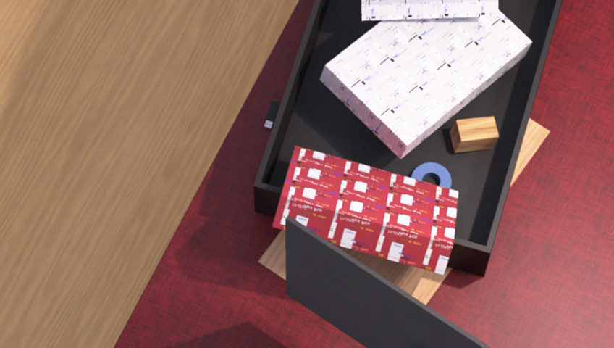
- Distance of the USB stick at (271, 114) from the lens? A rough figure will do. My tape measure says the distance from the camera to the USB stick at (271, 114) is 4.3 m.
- You said it's 4.3 m.
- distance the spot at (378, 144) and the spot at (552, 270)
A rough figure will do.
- I get 0.4 m.
